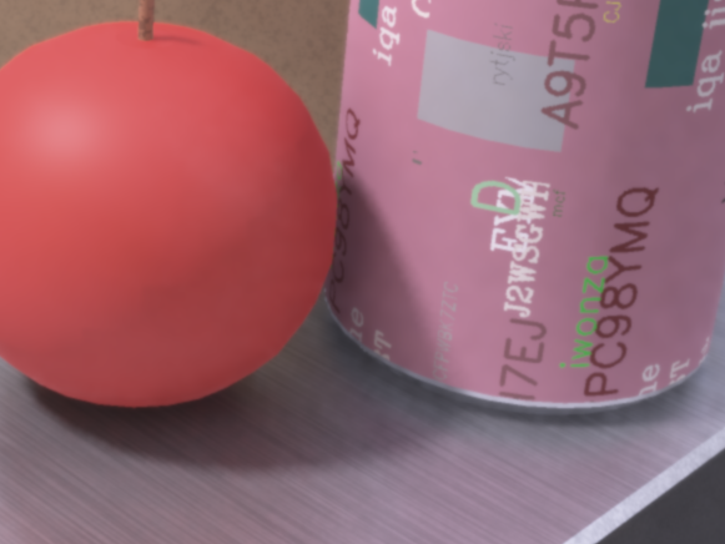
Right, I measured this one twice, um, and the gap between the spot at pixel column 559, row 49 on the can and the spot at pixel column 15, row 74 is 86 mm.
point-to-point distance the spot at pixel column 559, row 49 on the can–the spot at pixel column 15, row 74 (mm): 86
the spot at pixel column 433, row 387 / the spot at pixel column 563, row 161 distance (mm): 50
